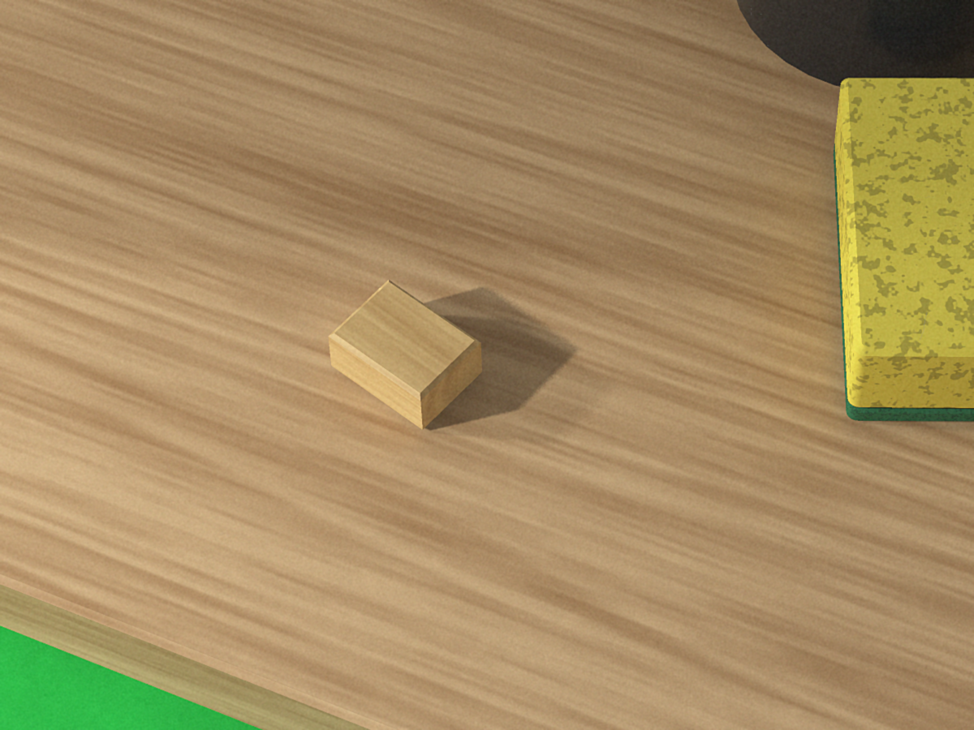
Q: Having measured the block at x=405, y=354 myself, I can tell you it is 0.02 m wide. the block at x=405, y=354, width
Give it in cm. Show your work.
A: Real span = 2.0 cm (as stated)
So the width is 2.0 cm.
